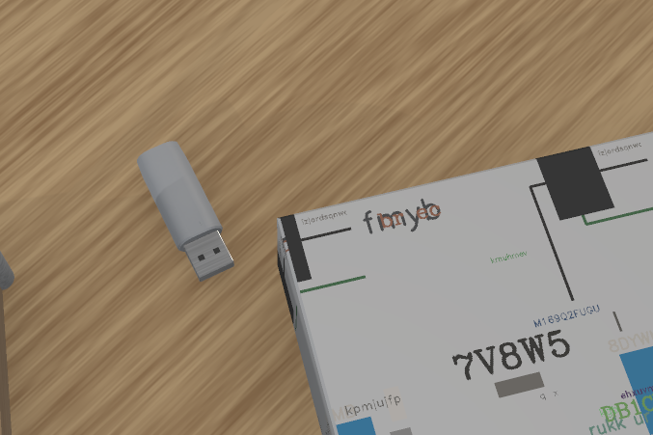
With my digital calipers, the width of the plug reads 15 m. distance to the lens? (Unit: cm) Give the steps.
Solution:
15 m can't be right, so I'll go by the picture.
Physical span ≈ 1.5 cm
Opposite edges: (164, 221), (207, 199)
Span in pixels = √((207 - 164)² + (221 - 199)²) = 48 px
Focal length ≈ 1170 px
Distance from the camera = focal length × physical span / span in pixels = 1170 × 1.5 / 48 = 36.6 cm
